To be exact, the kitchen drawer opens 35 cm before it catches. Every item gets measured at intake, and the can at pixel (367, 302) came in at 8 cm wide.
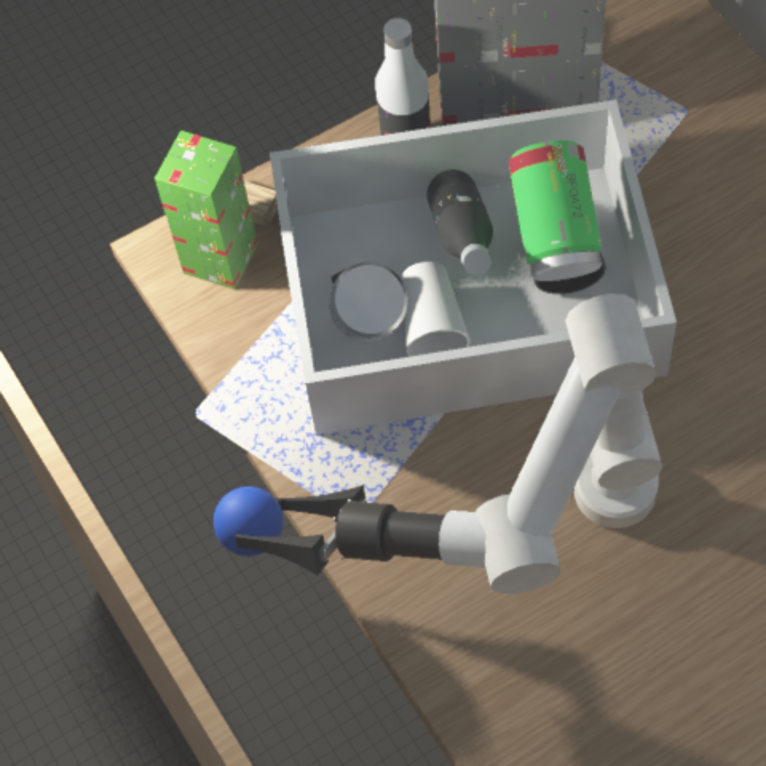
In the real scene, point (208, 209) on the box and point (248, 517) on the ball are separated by 34 cm, point to point.
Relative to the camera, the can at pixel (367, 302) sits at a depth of 190 cm.
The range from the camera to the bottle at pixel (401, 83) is 194 cm.
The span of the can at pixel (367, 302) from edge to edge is 8 cm.
